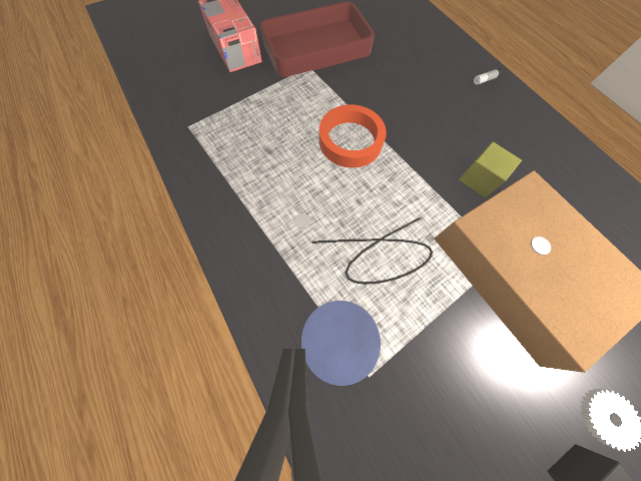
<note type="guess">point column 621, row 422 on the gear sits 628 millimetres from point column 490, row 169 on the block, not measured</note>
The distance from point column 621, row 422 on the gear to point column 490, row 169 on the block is 313 millimetres.
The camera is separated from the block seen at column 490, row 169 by 347 millimetres.
